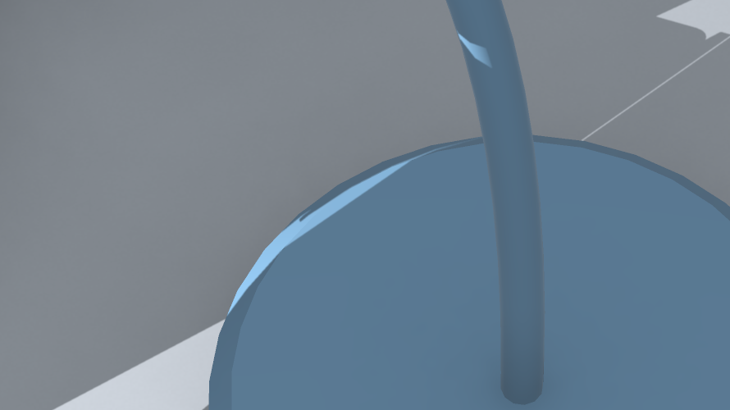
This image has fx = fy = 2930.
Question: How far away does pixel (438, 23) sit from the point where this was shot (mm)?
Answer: 668 mm

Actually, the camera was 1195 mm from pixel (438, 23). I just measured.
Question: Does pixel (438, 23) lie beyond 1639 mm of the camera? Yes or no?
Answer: no

